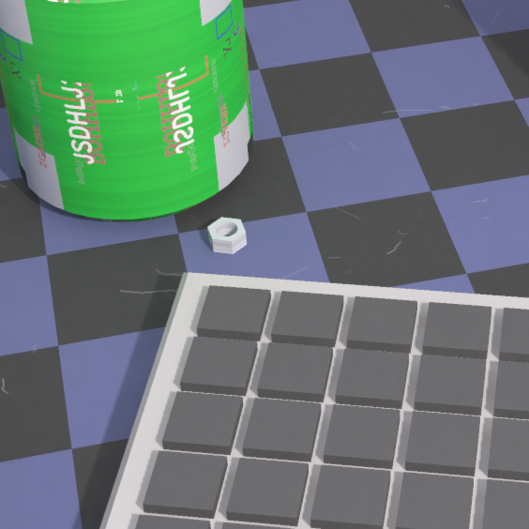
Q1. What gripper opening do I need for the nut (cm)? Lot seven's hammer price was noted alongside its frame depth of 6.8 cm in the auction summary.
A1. 1 centimeter

